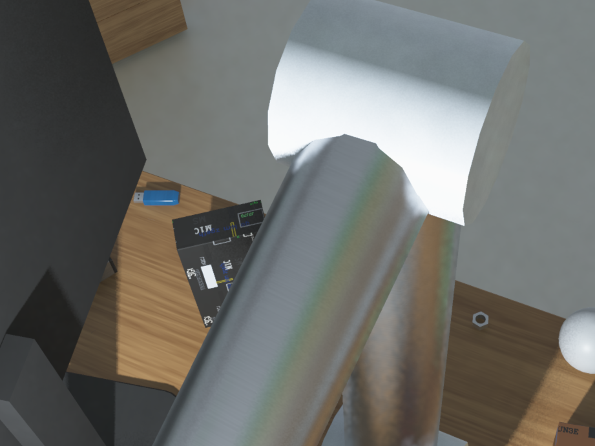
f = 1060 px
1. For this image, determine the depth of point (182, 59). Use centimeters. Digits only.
246.8
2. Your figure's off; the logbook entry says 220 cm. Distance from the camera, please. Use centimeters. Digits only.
220
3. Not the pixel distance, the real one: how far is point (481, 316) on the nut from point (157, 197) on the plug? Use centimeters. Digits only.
35.6
